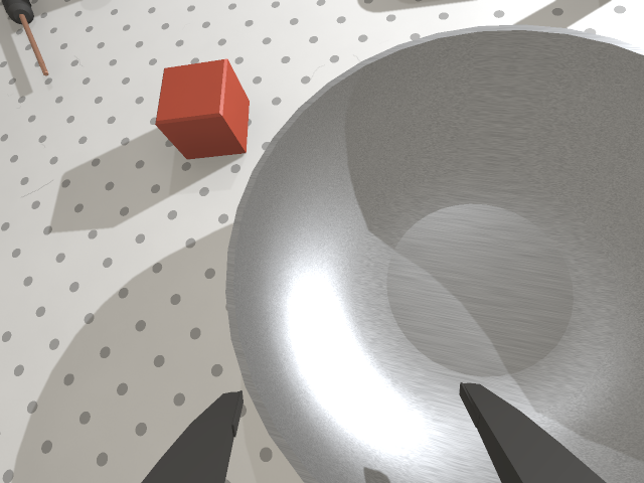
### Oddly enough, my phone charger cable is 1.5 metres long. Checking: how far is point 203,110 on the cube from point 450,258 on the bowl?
It comes to 0.143 metres.

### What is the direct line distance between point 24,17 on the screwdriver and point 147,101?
I'd say 0.137 metres.

